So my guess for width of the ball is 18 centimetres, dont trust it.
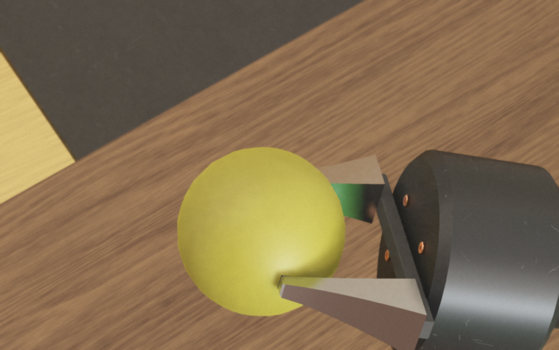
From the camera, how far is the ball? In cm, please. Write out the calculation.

Physical size ≈ 6.6 cm
Edge pixels: (200, 289), (320, 172)
Apparent size = sqrt((320 - 200)^2 + (289 - 172)^2) = 168 px
Focal length ≈ 1800 px
Depth = focal length * physical size / apparent size = 1800 * 6.6 / 168 = 70.7 cm
